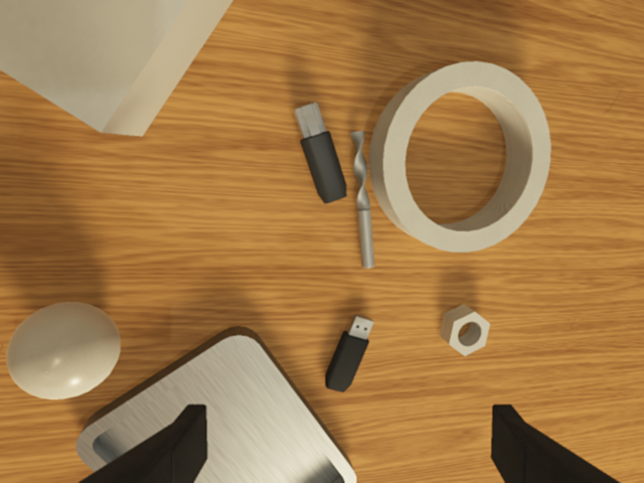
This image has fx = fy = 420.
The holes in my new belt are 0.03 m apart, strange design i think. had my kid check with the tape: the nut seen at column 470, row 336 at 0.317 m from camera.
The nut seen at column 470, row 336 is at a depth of 0.317 m.
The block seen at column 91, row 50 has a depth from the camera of 0.167 m.
